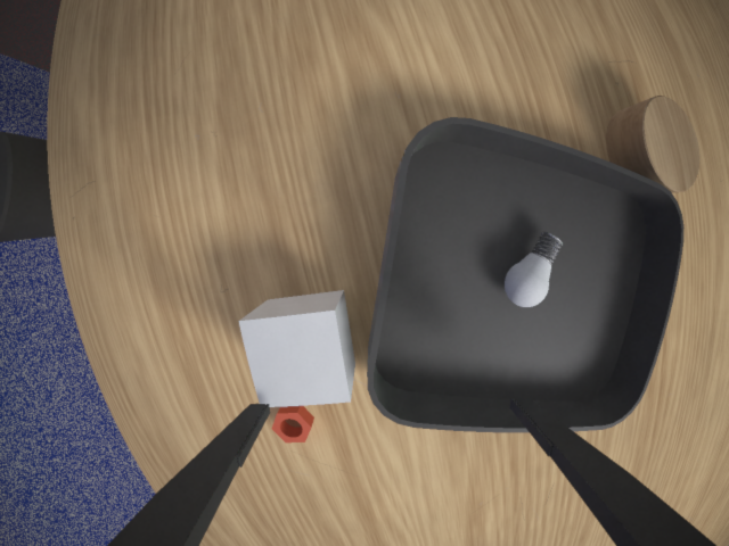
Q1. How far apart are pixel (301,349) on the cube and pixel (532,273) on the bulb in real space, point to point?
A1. 10.1 centimetres

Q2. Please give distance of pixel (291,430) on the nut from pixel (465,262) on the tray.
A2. 12.7 centimetres

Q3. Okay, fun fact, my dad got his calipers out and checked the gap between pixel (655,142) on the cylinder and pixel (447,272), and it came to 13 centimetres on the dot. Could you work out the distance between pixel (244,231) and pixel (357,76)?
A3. 9.5 centimetres

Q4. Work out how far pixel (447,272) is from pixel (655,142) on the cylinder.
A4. 13 centimetres

